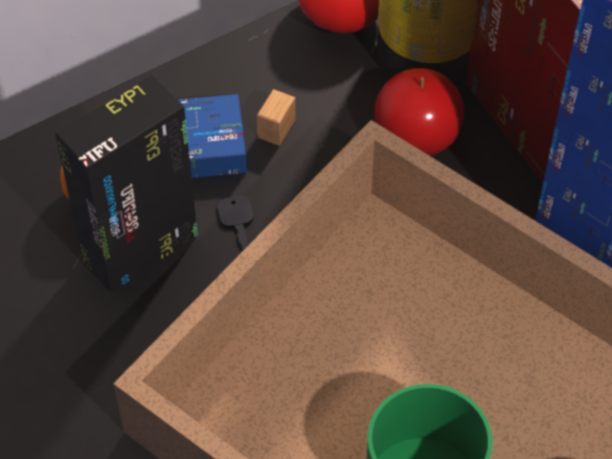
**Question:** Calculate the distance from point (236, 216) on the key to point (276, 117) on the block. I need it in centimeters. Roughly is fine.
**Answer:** 9

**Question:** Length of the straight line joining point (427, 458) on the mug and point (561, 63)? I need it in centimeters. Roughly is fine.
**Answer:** 31

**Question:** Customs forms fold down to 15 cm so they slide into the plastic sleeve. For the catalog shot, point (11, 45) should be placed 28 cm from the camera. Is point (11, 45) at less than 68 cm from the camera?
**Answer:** No

